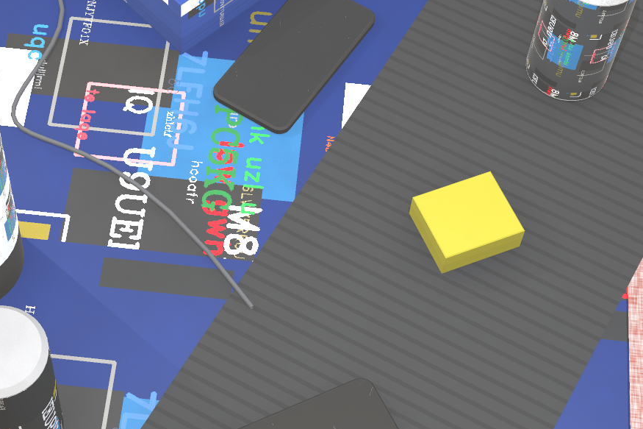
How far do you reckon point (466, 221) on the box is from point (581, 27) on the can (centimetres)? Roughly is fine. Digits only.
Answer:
17
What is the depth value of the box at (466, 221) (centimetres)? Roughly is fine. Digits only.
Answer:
112
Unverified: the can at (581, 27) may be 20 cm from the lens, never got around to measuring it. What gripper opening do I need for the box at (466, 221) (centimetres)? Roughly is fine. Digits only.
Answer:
7
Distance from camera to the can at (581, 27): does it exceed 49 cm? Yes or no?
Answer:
Yes
